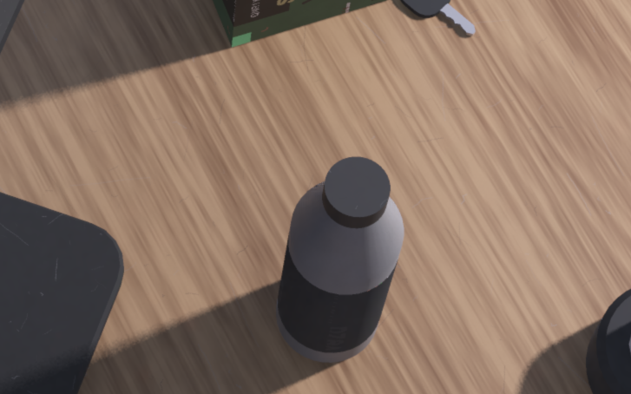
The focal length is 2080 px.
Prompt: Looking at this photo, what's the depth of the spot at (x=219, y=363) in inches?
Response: 42.2 inches

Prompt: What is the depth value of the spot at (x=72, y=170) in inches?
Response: 43.6 inches

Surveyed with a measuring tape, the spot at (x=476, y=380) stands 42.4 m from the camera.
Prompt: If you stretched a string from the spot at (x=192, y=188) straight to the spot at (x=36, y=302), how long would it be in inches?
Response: 4.2 inches

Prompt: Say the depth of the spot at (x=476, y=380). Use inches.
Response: I think there's been a mix-up: it looks like 42.4 inches, not 42.4 m.

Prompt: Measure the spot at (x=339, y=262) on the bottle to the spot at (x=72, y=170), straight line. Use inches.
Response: 8.1 inches

